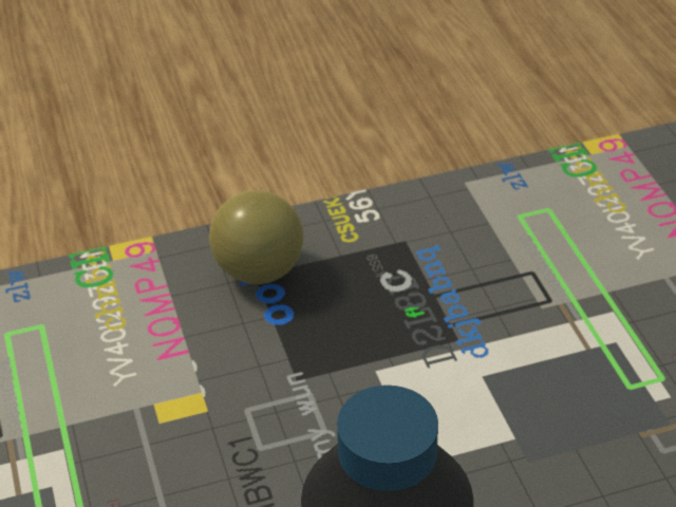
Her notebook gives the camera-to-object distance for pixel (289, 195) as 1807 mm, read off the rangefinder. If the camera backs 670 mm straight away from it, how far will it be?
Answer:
It works out to 2477 mm.
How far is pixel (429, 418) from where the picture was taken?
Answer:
It's 393 mm away.
